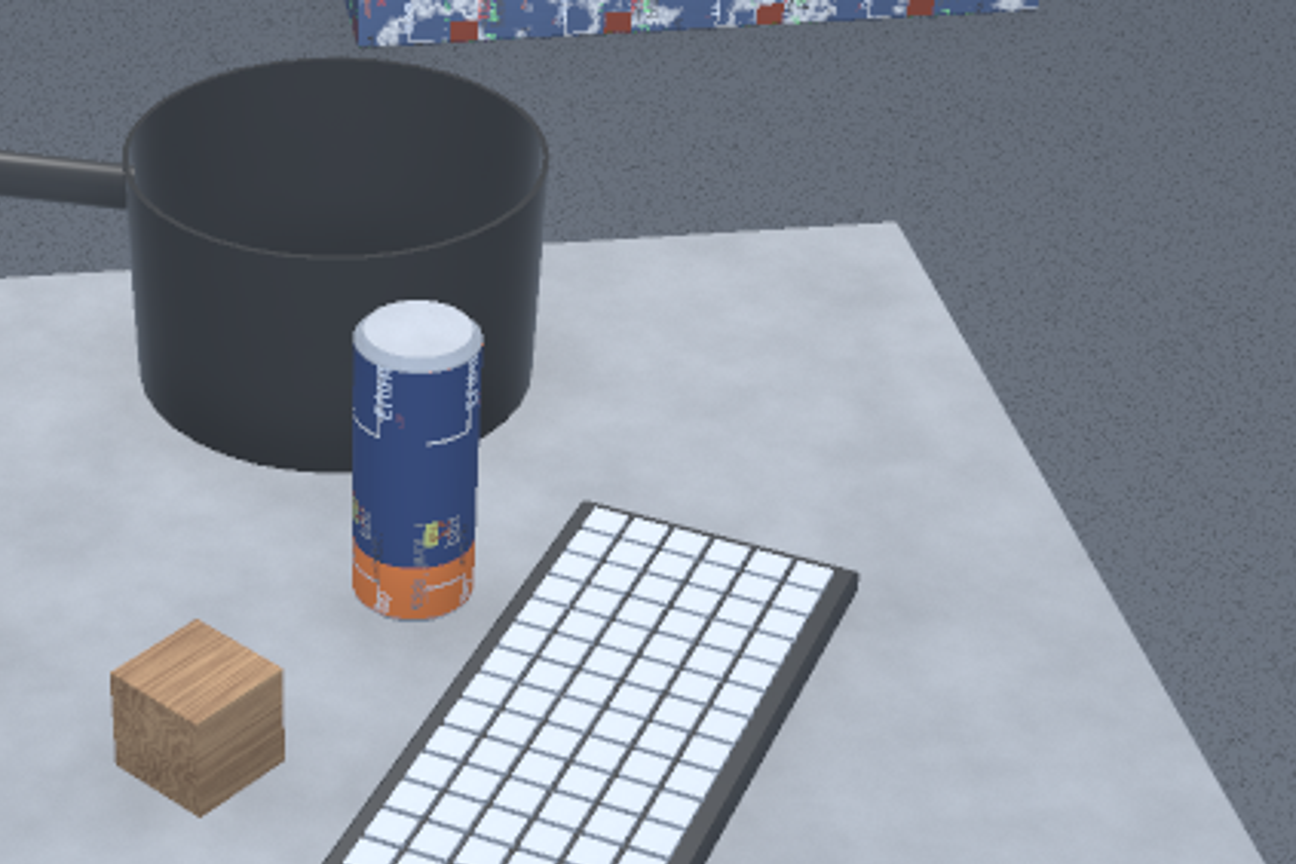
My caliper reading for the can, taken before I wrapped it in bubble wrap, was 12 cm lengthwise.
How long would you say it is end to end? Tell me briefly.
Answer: No need to estimate: it's 12 cm.
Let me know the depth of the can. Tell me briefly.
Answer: 98 cm.
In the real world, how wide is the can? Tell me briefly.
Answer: 4 cm wide.
